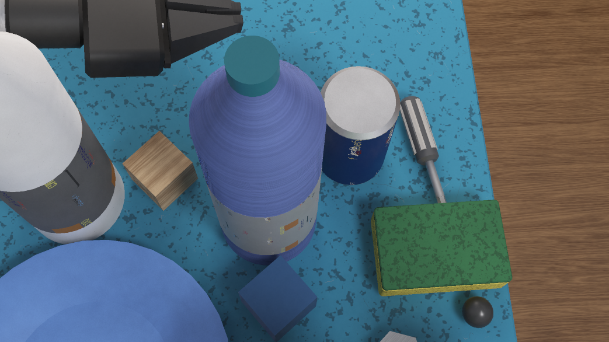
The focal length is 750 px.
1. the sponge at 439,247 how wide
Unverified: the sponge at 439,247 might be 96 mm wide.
Approximately 76 mm.
